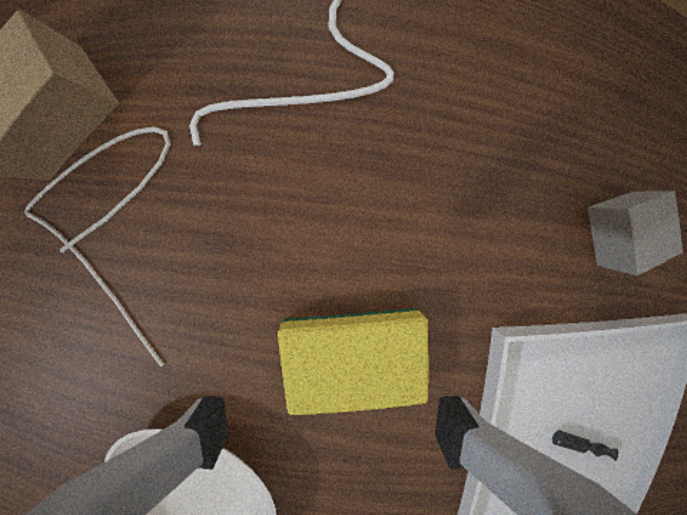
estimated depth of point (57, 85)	0.15 metres
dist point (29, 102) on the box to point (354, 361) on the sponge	0.23 metres
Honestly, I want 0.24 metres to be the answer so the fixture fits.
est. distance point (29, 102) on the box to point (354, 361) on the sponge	0.23 metres
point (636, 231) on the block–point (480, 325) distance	0.12 metres
